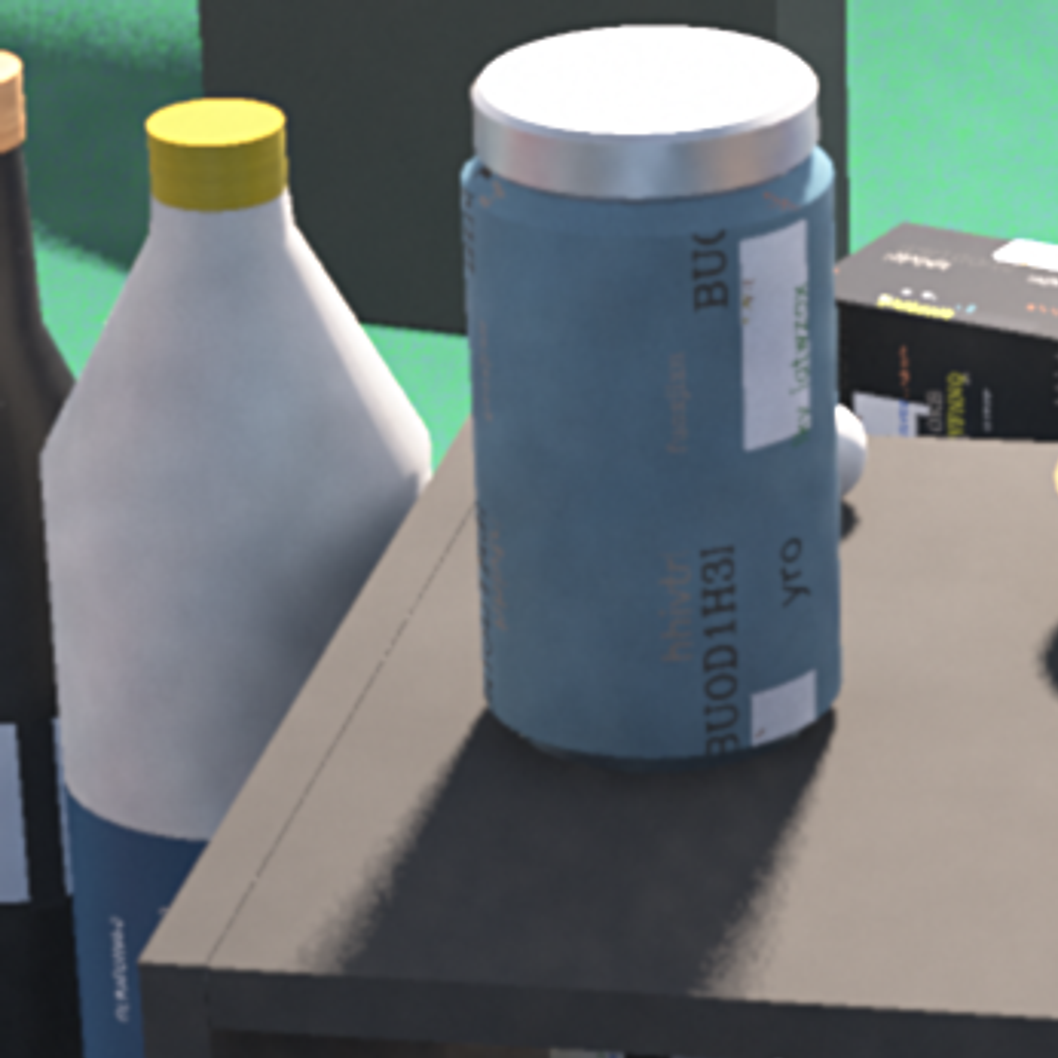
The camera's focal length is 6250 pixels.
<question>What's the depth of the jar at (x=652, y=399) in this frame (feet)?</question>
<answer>4 feet</answer>
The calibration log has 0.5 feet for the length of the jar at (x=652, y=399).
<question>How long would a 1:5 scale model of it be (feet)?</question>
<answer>0.1 feet</answer>
